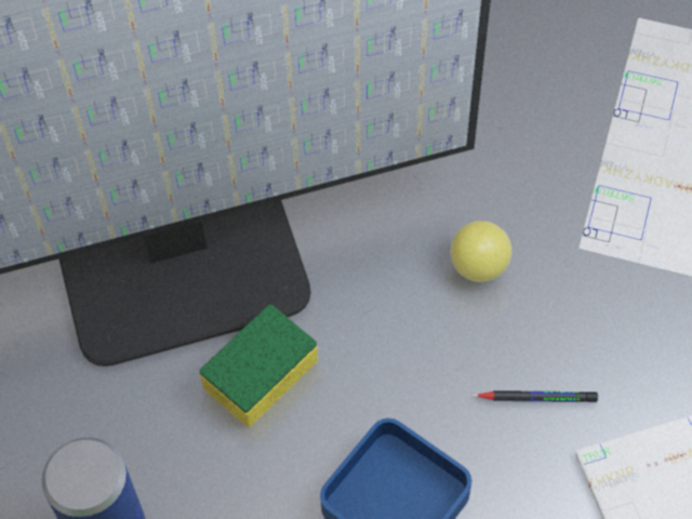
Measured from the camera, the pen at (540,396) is 124.3 cm away.
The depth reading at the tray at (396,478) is 121.2 cm.
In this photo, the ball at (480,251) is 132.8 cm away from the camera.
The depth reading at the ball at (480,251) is 132.8 cm.
